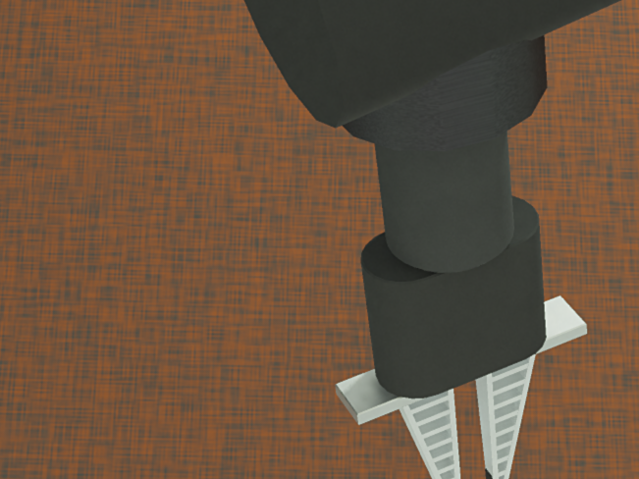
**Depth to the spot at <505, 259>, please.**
Roughly 0.828 meters from the viewpoint.

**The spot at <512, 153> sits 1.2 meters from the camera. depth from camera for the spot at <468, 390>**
It's 1.14 meters away.

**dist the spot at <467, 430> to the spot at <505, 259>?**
It comes to 0.255 meters.

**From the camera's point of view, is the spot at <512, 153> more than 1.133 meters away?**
yes

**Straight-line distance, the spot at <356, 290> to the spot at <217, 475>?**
0.13 meters

